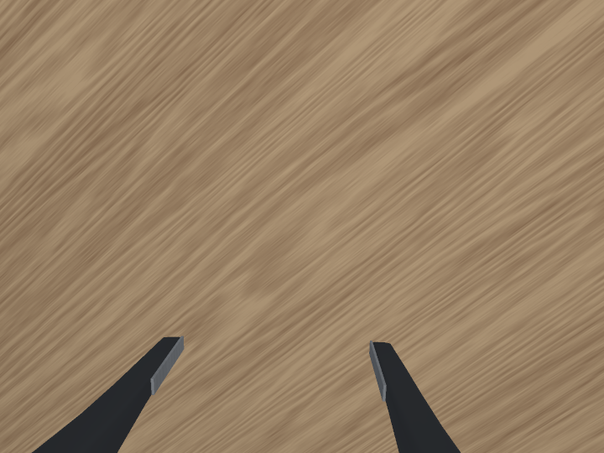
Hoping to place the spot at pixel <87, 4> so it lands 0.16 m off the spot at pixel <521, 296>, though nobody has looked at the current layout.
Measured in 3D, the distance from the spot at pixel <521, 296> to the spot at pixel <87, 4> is 0.252 m.
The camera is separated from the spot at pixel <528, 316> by 0.206 m.
